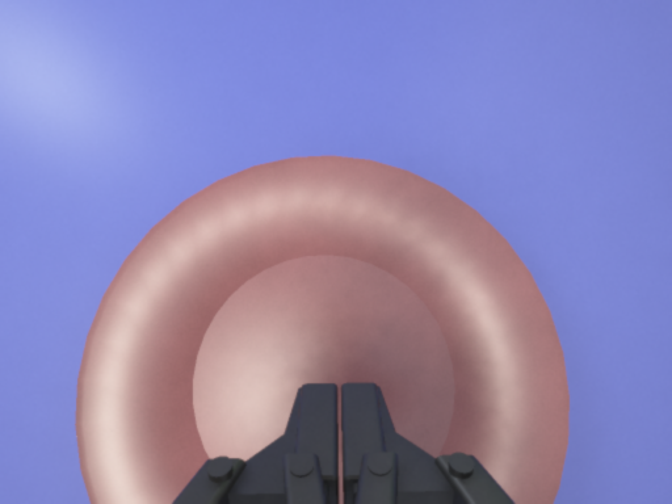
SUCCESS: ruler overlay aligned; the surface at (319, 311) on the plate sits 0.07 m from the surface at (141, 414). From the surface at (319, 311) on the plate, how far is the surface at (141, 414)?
0.07 m.
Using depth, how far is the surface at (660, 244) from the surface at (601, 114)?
0.057 m.
